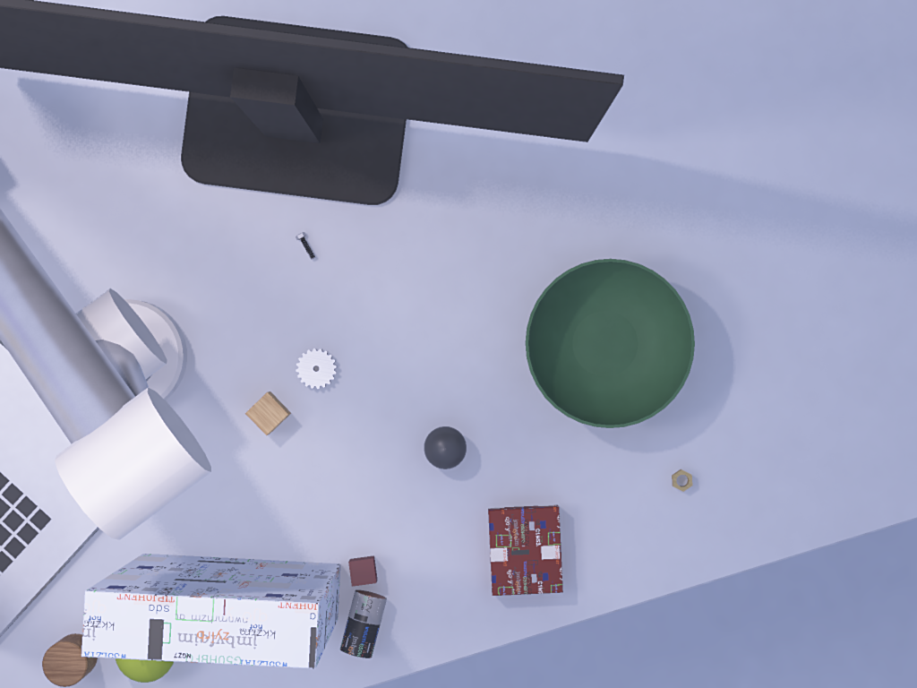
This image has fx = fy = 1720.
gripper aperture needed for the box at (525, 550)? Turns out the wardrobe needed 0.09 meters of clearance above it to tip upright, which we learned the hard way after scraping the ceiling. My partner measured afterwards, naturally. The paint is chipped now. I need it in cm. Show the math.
Distance from the camera ≈ 171.0 cm
Opposite edges: (489, 551), (560, 548)
Span in pixels = √((560 − 489)² + (551 − 548)²) = 71 px
True span = distance from the camera × span in pixels ÷ focal length = 171.0 × 71 ÷ 1720 = 7.1 cm
